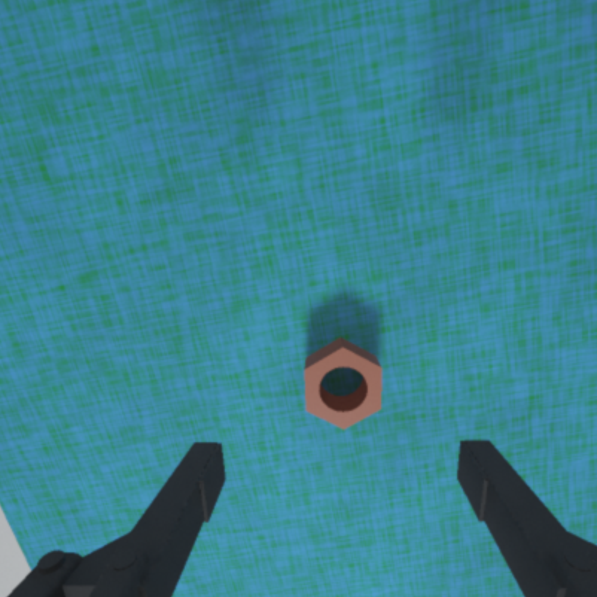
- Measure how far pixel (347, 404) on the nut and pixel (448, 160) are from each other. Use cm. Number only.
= 13.1
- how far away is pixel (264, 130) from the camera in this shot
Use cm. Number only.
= 19
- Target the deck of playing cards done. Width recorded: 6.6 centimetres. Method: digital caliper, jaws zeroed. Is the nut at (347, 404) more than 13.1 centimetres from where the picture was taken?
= Yes
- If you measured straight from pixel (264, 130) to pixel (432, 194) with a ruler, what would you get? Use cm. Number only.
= 8.6
